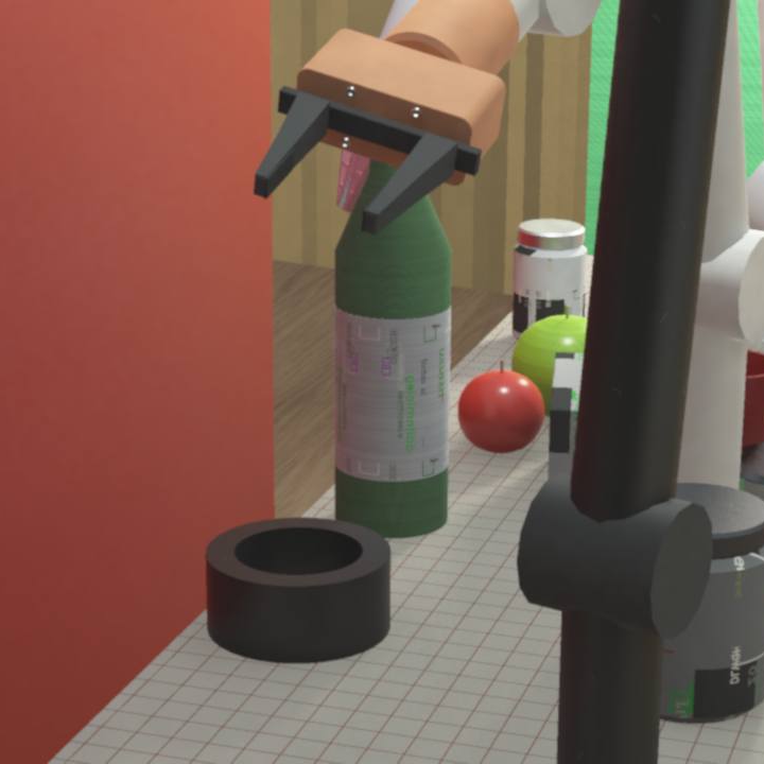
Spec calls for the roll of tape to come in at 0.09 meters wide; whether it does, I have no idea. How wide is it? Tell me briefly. Close to 0.11 meters.
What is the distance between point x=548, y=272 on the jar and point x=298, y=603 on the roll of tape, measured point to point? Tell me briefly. ~0.66 meters
